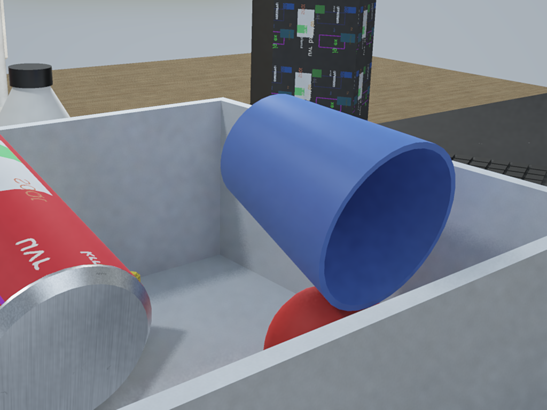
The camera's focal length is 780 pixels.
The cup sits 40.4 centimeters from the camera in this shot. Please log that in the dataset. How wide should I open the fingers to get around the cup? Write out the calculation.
Depth = 40.4 cm (from the question)
Endpoints: (275, 241), (398, 131)
Size in pixels = sqrt((398 - 275)^2 + (241 - 131)^2) = 165 px
True size = depth * size in pixels / focal length = 40.4 * 165 / 780 = 8.5 cm
